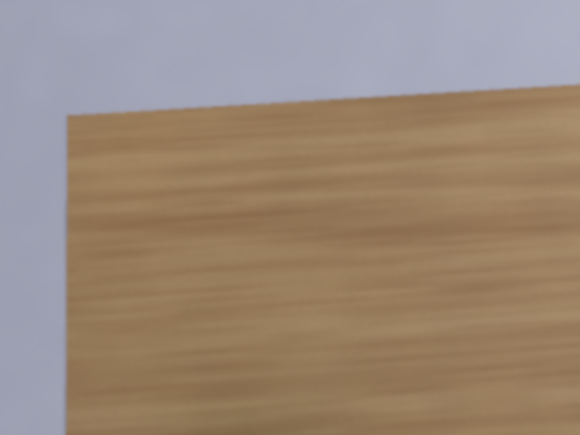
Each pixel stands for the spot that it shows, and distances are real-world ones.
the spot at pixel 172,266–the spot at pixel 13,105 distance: 2.2 in
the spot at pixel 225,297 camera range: 6.4 in
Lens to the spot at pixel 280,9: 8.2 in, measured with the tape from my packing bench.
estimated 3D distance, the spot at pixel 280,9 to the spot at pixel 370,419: 4.3 in
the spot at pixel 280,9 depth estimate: 8.2 in
